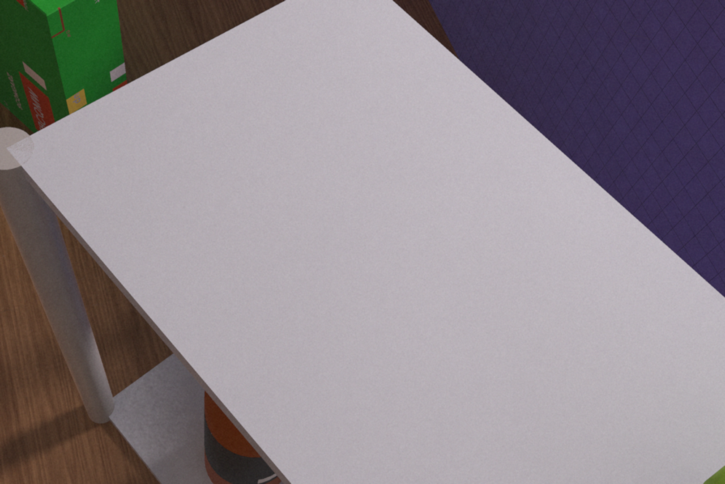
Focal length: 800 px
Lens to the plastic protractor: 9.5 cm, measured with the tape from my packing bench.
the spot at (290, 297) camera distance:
28.7 cm
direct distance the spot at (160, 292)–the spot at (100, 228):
3.4 cm
